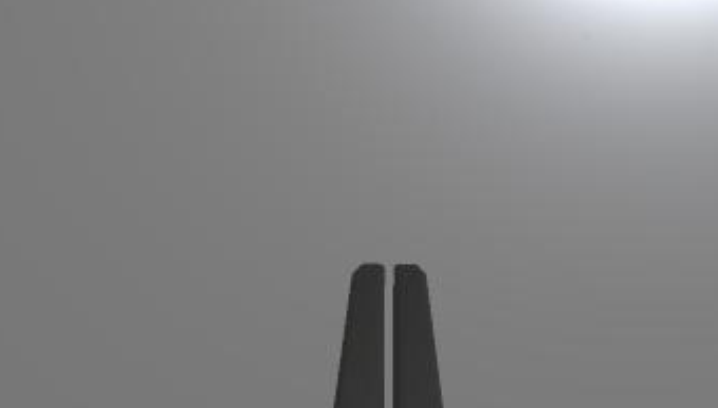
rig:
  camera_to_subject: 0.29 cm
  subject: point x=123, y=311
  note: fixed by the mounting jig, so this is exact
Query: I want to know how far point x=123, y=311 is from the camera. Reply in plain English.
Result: I think there's been a mix-up: it looks like 0.286 m, not 0.29 cm.
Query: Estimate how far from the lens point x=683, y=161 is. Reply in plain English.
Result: Somewhere near 0.288 m.
